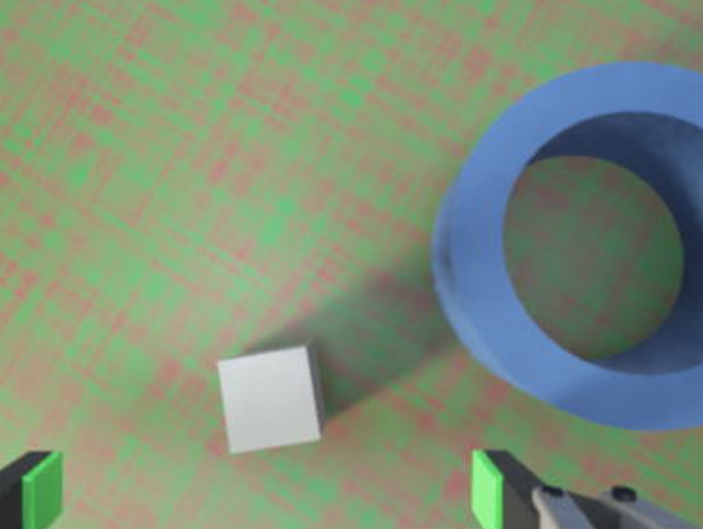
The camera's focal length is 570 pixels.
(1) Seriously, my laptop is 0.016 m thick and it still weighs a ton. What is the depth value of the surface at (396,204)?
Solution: Roughly 0.216 m.
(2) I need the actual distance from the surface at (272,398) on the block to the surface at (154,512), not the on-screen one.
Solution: The distance is about 0.073 m.
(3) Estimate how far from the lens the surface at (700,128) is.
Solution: The surface at (700,128) sits about 0.168 m away.
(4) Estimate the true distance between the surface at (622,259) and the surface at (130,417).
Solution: 0.193 m or so.
